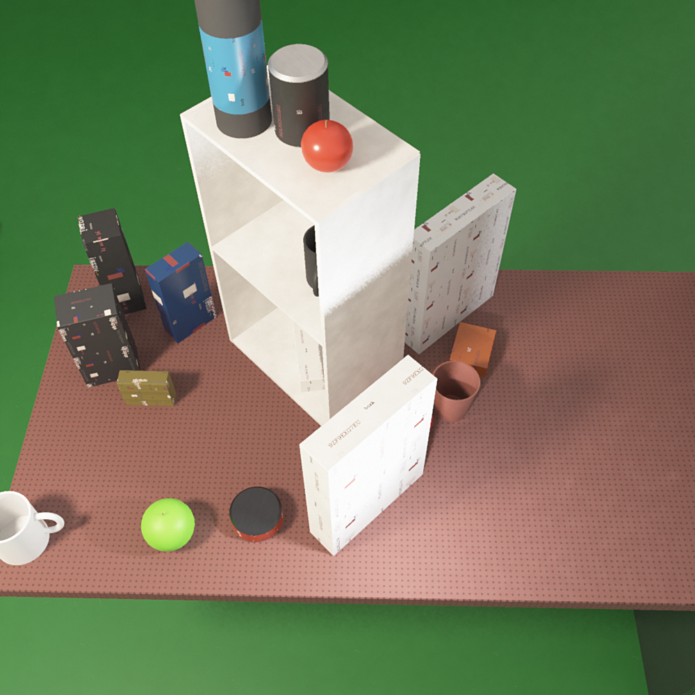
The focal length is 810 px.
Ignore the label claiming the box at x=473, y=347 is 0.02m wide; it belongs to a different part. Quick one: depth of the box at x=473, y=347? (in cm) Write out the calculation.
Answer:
Physical span ≈ 6.8 cm
Edges: (454, 344), (490, 353)
Span in pixels = √((490 − 454)² + (353 − 344)²) = 37 px
Distance = focal length × physical span ÷ span in pixels = 810 × 6.8 ÷ 37 = 148.9 cm
